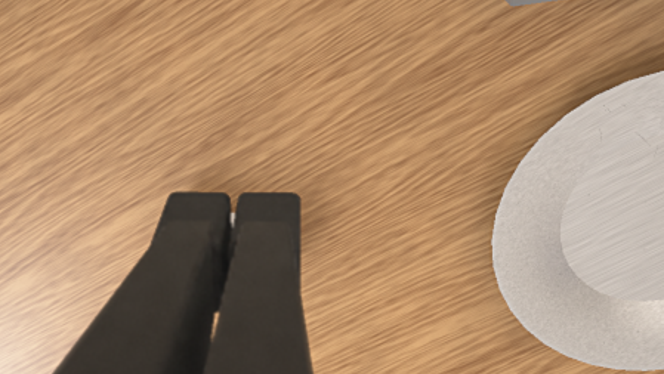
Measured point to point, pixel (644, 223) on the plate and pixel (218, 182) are 24.3 centimetres apart.
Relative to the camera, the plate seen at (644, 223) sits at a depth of 42.2 centimetres.
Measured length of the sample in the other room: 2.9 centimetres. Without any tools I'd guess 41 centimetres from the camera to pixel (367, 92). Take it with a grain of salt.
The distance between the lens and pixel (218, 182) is 41.5 centimetres.
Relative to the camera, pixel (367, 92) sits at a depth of 39.1 centimetres.
